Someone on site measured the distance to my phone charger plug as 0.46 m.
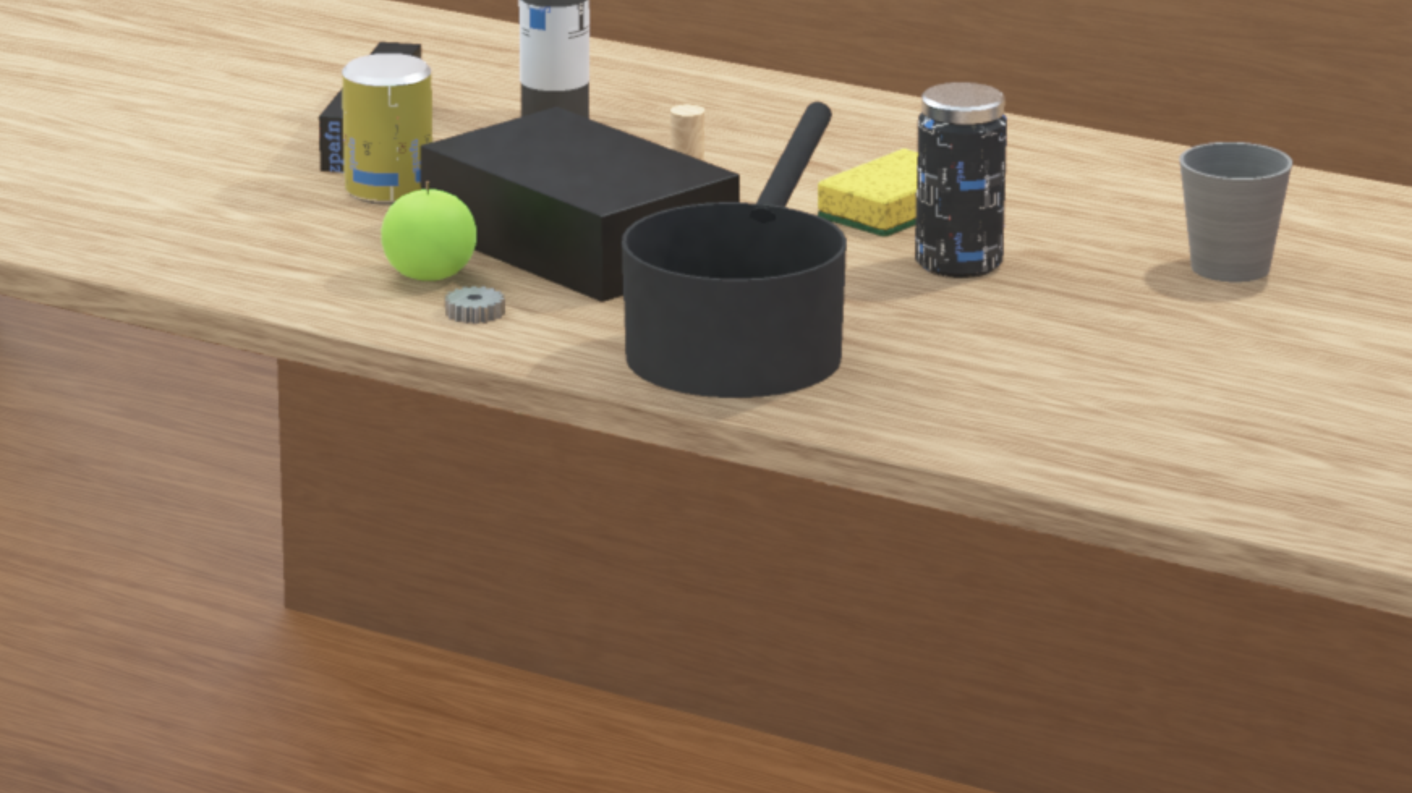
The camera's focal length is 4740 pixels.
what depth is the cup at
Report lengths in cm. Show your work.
Real size ≈ 7.5 cm
Edges: (1186, 212), (1281, 212)
Size in the image = 1281 - 1186 = 95 px
Depth = focal length * real size / size in the image = 4740 * 7.5 / 95 = 374.2 cm
